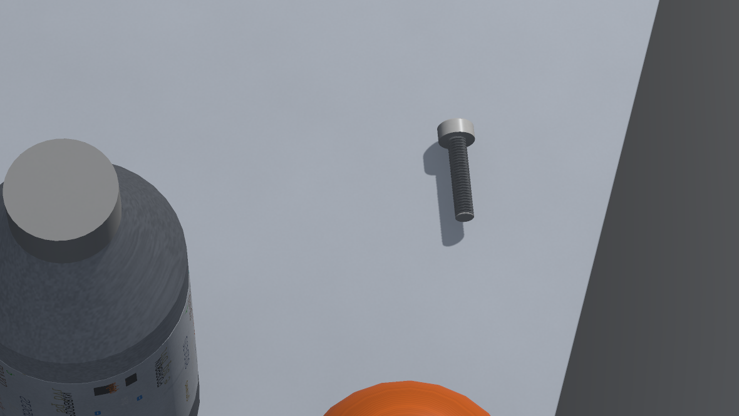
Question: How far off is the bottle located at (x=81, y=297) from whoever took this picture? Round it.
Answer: About 31in

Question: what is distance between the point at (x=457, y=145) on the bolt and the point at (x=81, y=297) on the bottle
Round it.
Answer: About 7in

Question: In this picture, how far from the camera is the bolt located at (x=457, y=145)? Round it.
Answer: About 36in

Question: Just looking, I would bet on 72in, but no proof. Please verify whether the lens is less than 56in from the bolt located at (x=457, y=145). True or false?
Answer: True

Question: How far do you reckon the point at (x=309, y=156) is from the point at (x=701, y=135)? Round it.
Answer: About 5in

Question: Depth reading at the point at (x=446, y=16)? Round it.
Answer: About 38in

